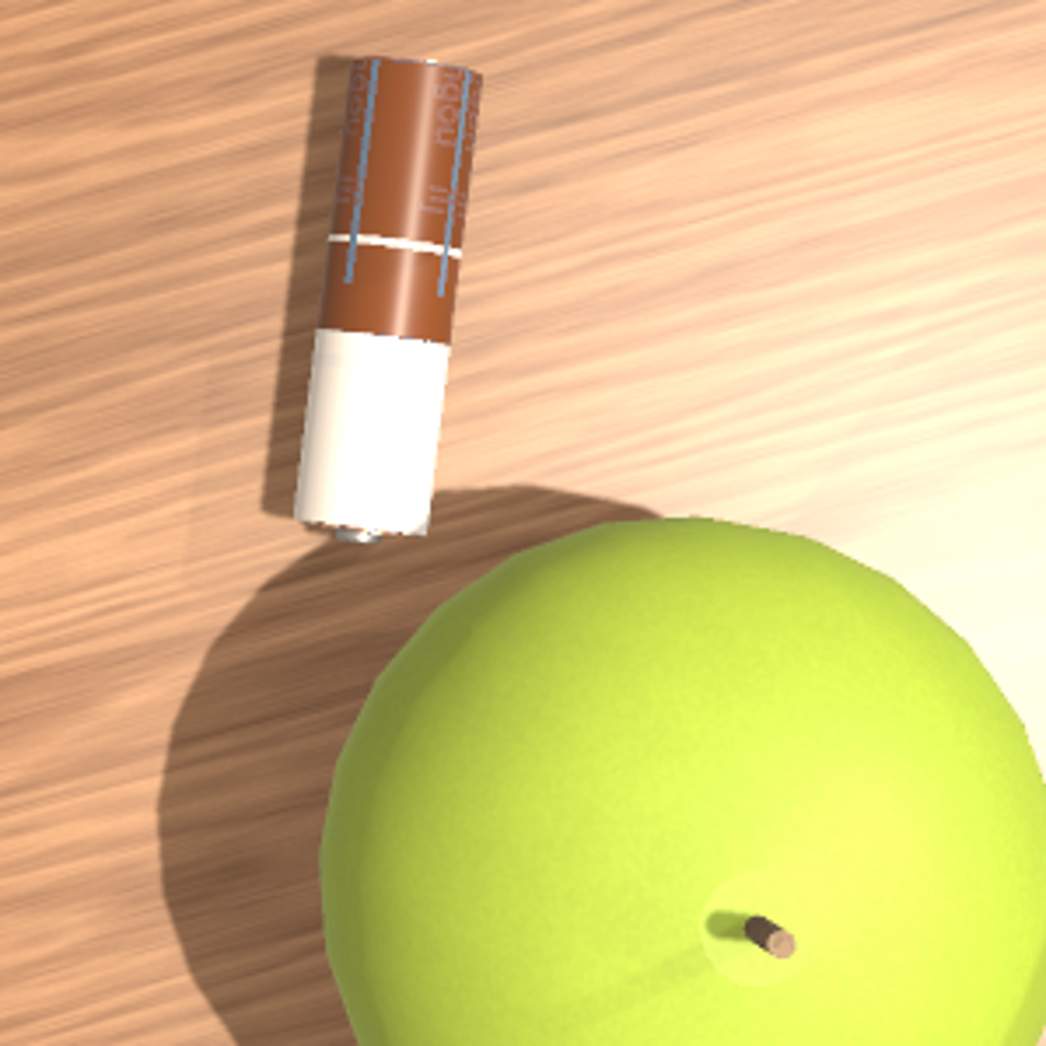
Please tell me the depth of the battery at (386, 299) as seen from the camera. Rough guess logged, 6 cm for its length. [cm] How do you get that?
Actual size ~ 5.1 cm
Edges: (357, 542), (418, 59)
Size in pixels = sqrt((418 - 357)**2 + (542 - 59)**2) = 487 px
Focal length ~ 3760 px
Distance = focal length * actual size / size in pixels = 3760 * 5.1 / 487 = 39.4 cm
